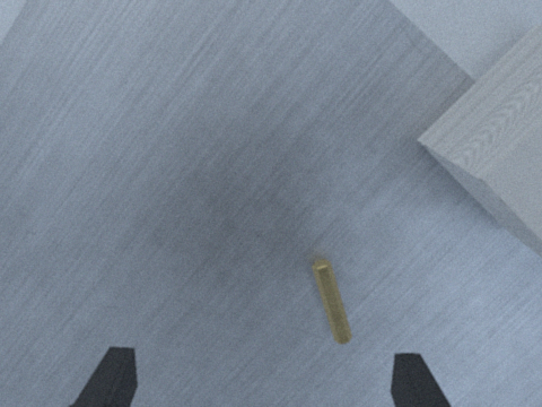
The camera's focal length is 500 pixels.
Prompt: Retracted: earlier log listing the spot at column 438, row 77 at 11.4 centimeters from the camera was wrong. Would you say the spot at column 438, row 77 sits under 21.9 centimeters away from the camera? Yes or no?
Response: Yes.

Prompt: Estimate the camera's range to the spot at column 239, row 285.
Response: 21.5 centimeters.

